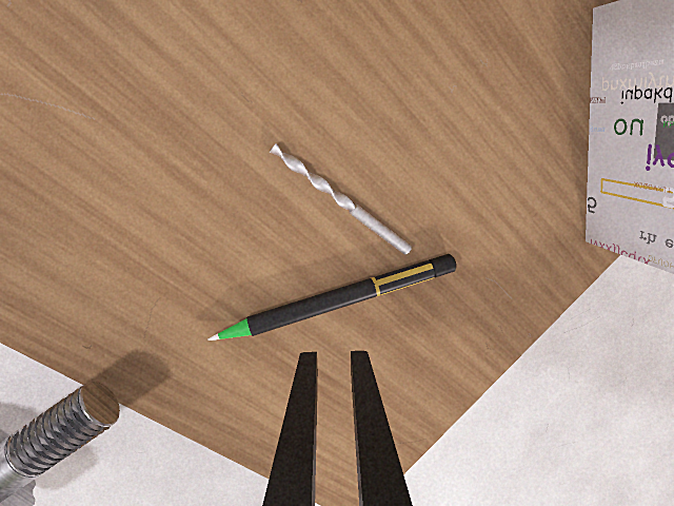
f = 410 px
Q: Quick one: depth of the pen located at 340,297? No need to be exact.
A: Around 19 centimetres
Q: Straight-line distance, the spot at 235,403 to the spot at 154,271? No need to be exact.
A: Around 8 centimetres
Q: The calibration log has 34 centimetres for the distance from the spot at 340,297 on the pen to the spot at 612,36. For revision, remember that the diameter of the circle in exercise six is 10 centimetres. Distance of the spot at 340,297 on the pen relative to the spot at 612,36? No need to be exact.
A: 34 centimetres
